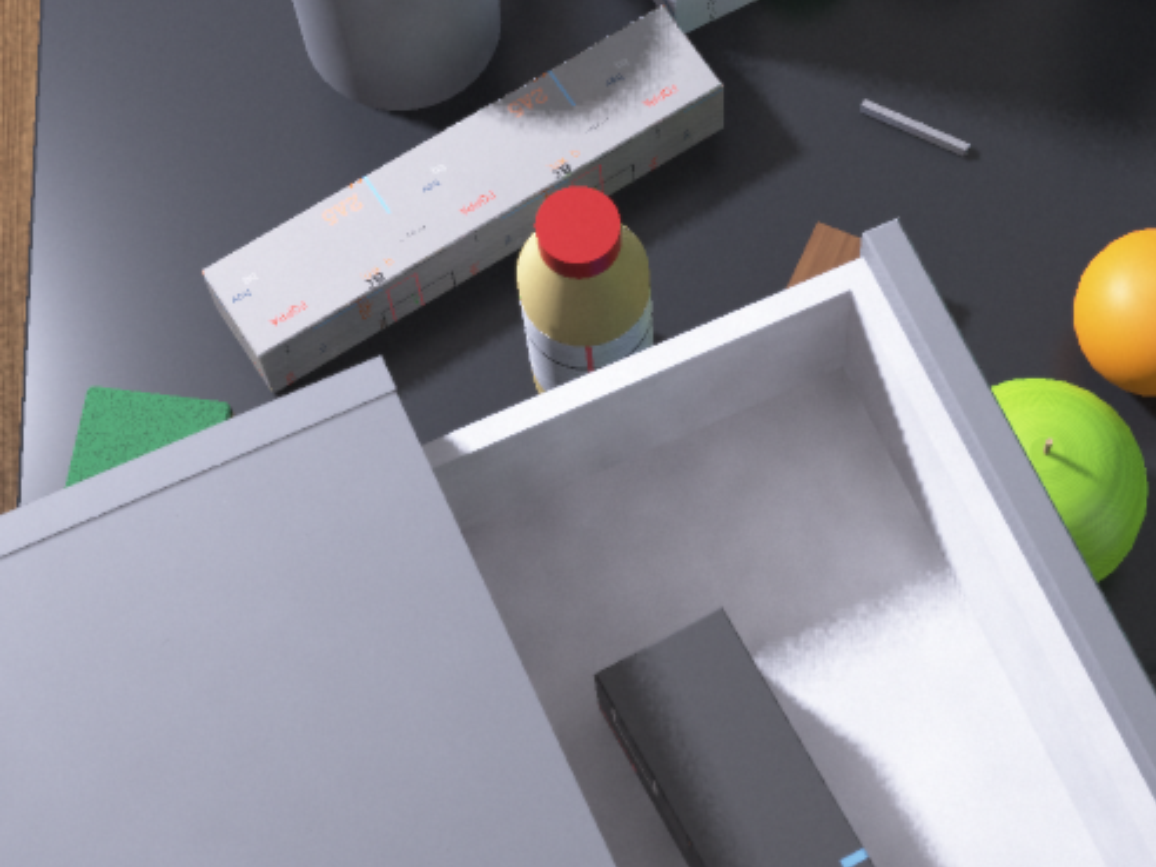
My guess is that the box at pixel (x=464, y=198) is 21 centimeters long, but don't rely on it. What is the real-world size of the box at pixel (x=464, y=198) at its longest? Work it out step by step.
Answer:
Distance from the camera ≈ 105.6 cm
Edges: (236, 332), (702, 58)
Size in pixels = √((702 − 236)² + (332 − 58)²) = 541 px
Focal length ≈ 2710 px
True size = distance from the camera × size in pixels ÷ focal length = 105.6 × 541 ÷ 2710 = 21.1 cm
